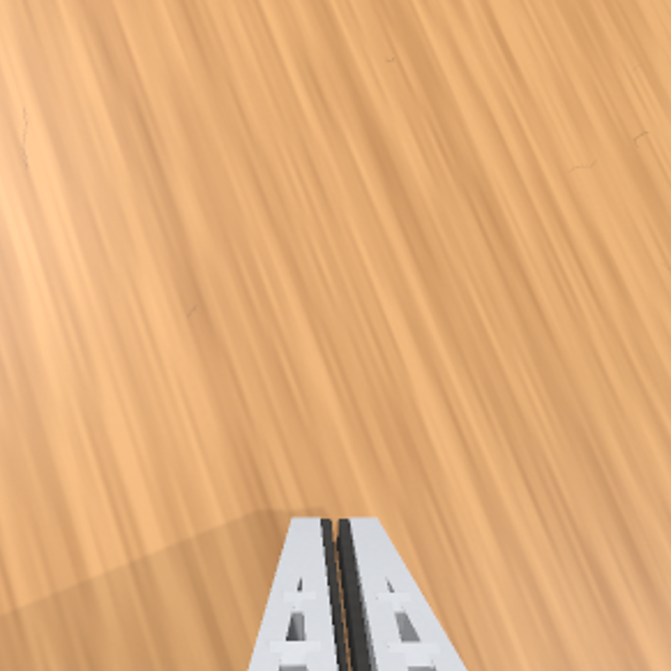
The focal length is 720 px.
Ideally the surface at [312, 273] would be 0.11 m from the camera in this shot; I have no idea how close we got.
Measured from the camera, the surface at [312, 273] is 0.128 m away.
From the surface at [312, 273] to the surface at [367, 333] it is 0.014 m.
